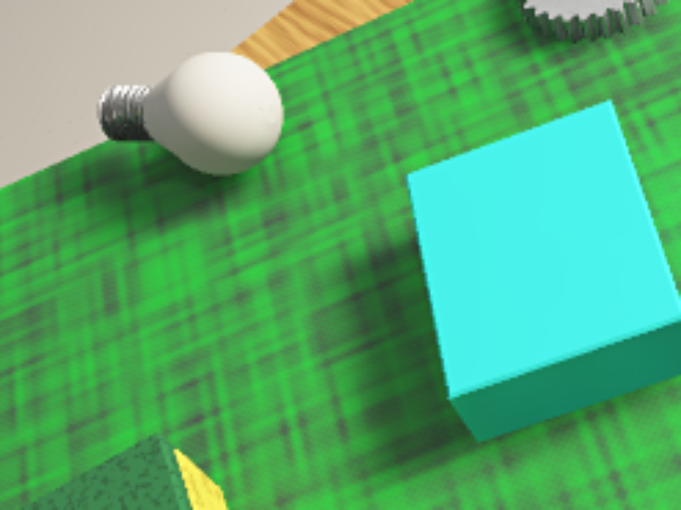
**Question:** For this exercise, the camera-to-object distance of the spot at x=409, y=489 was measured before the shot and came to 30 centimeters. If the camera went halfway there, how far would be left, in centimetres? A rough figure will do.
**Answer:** 15 centimeters

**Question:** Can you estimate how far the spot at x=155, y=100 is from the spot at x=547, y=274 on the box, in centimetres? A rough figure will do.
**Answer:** ~14 centimeters

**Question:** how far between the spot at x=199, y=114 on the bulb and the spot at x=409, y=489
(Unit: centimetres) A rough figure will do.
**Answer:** ~13 centimeters

